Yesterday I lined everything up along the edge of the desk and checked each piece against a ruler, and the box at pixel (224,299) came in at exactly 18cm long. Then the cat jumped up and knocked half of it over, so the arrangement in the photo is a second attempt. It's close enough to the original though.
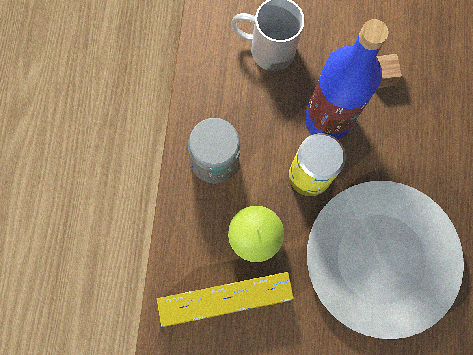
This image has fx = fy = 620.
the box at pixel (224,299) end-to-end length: 18cm
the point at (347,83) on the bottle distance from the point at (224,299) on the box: 32.6cm
